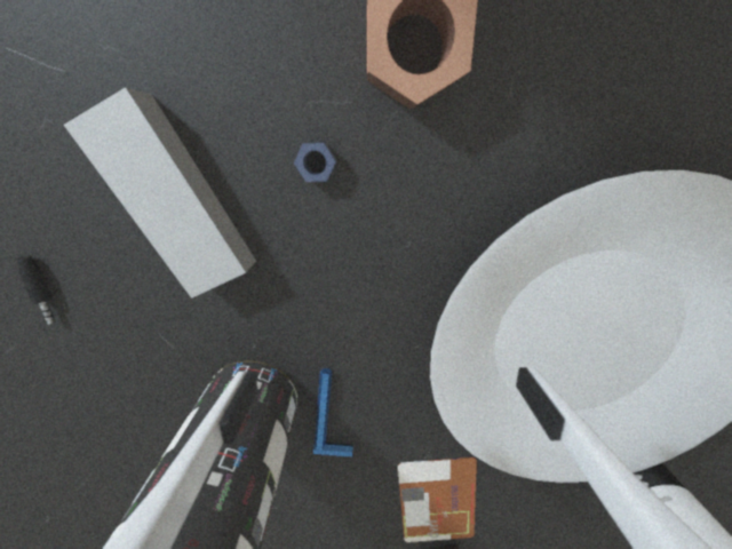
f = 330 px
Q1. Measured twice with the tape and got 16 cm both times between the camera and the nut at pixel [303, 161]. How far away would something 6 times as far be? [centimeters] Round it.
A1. That comes to 96 cm.

